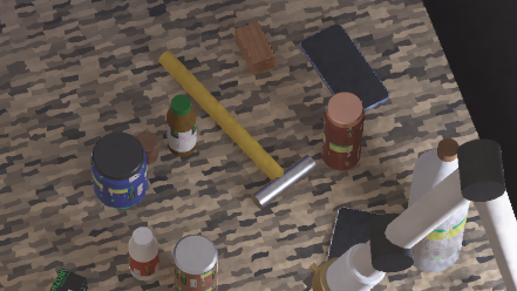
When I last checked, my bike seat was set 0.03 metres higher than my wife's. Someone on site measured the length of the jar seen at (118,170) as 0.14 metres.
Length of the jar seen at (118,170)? The true length of the jar seen at (118,170), not its pixel size, is 0.14 metres.
